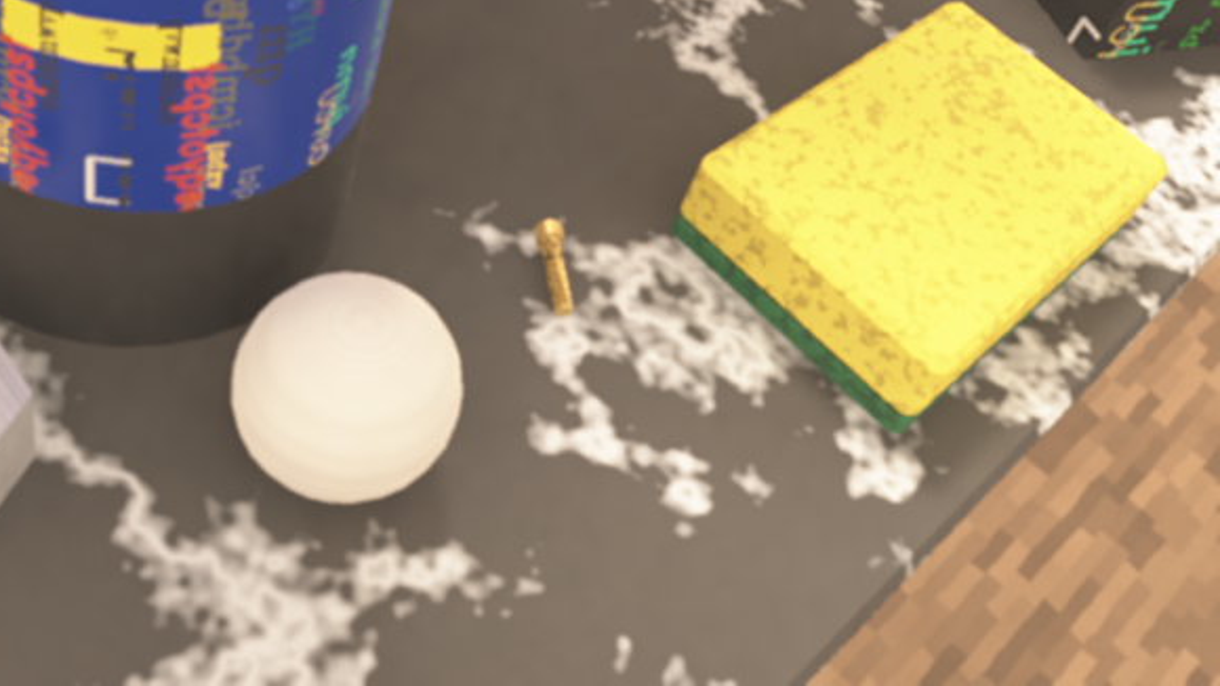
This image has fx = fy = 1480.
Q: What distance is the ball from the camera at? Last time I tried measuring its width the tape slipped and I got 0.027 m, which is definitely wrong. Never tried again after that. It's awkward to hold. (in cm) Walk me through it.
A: Physical size ~ 3.8 cm
Edges: (232, 388), (459, 388)
Size in the image = 459 - 232 = 227 px
Depth = focal length * physical size / size in the image = 1480 * 3.8 / 227 = 24.8 cm
